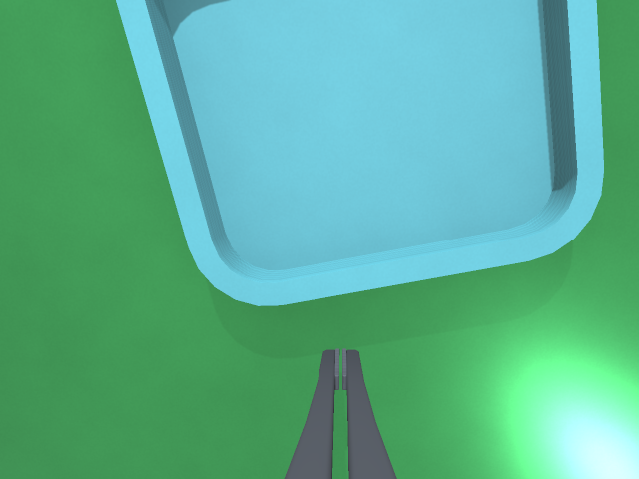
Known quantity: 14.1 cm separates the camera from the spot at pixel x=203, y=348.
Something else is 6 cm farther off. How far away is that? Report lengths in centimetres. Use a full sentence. That comes to 20.1 cm.
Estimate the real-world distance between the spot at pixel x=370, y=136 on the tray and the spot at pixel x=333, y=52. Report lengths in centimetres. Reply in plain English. Straight-line distance, the spot at pixel x=370, y=136 on the tray to the spot at pixel x=333, y=52: 2.6 cm.
